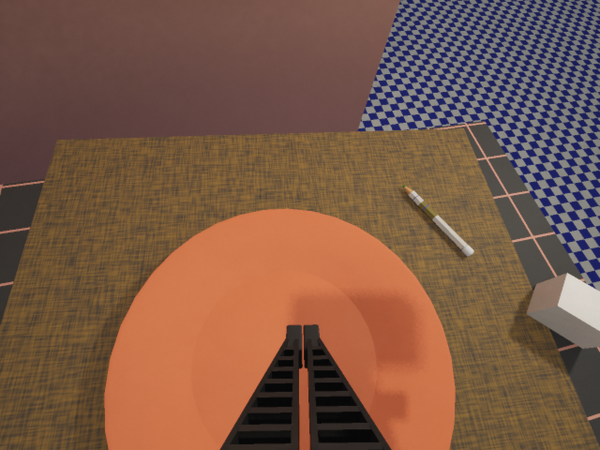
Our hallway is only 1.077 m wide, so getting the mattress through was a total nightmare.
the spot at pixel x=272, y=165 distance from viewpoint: 0.331 m.
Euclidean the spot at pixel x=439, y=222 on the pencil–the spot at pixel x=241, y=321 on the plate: 0.208 m.
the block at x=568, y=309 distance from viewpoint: 0.247 m.
